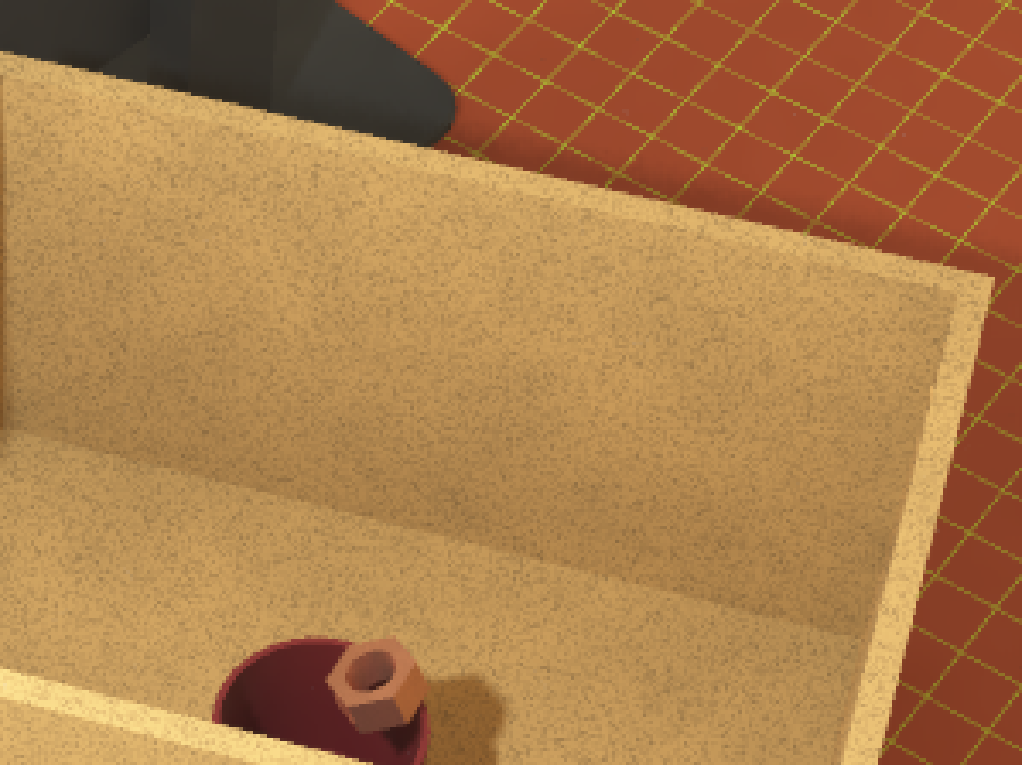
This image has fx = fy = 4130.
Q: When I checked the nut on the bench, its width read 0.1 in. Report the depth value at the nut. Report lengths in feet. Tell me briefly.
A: 5.3 ft, roughly.
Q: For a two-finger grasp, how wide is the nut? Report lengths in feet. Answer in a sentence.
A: It looks closer to 0.1 ft, so I'd double-check that 0.1 in.
